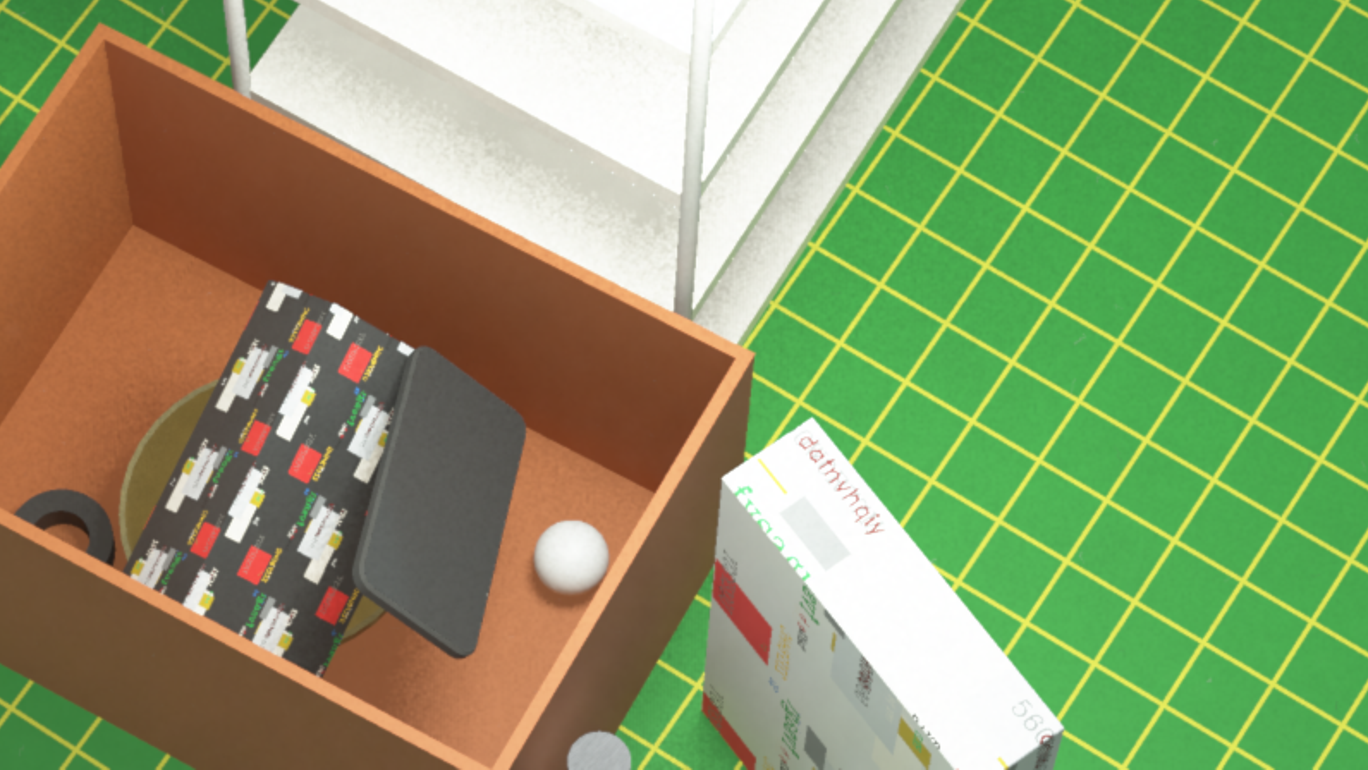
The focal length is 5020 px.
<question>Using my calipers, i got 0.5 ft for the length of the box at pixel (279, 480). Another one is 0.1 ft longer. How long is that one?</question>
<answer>0.6 ft</answer>
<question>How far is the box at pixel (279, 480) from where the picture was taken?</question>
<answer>~7.5 ft</answer>
